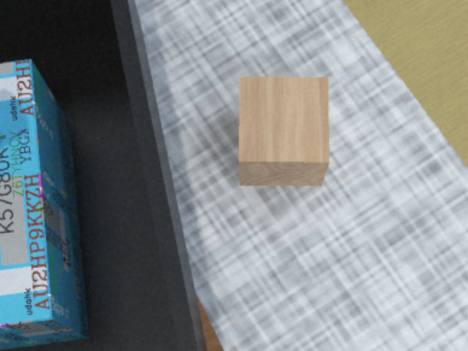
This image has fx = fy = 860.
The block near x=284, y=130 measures 4.8 cm across.
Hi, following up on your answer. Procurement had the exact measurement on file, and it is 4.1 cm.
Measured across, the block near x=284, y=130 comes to 4.1 cm.
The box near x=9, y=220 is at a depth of 34.4 cm.
